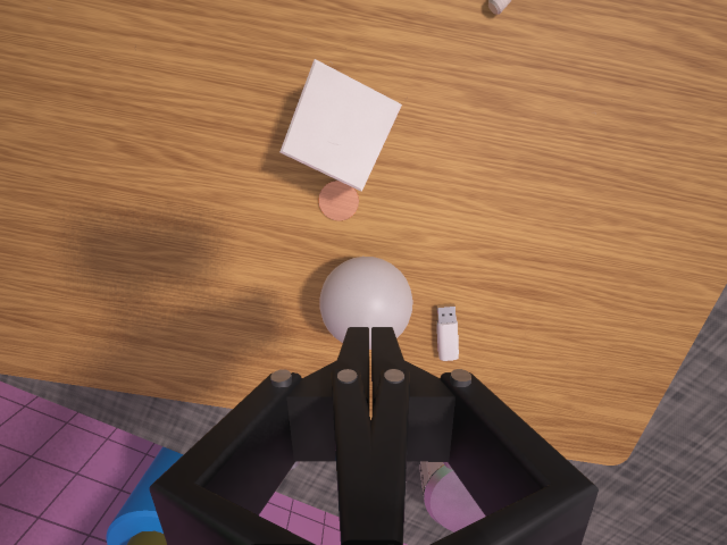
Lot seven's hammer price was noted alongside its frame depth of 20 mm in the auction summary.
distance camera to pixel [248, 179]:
229 mm
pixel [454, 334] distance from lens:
253 mm
